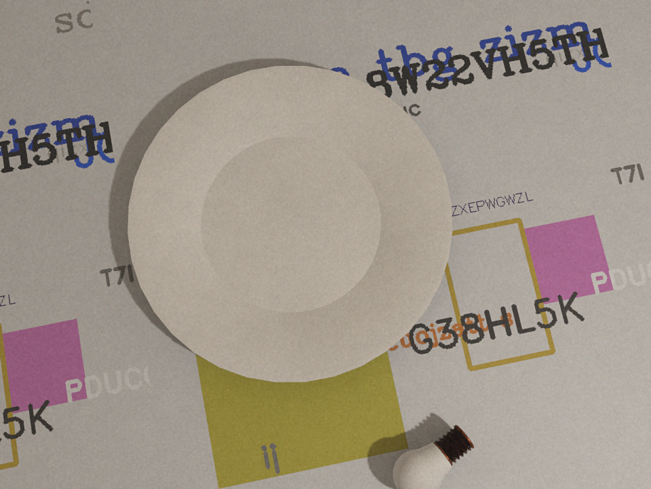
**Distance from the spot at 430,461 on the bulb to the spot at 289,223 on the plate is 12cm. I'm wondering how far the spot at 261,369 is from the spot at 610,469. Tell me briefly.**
Straight line: 15.7cm.

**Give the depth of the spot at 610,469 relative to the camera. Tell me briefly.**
35.6cm.

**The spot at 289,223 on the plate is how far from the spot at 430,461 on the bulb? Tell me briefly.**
It comes to 12cm.

